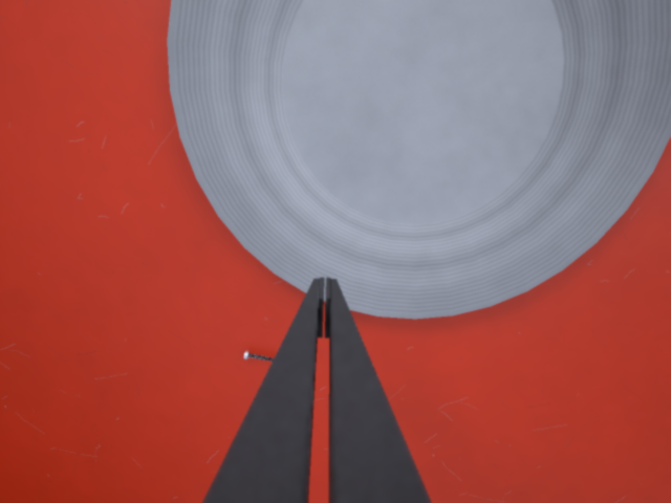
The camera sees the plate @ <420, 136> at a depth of 207 mm.
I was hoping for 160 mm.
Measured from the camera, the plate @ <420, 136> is 207 mm away.
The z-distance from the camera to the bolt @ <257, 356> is 250 mm.
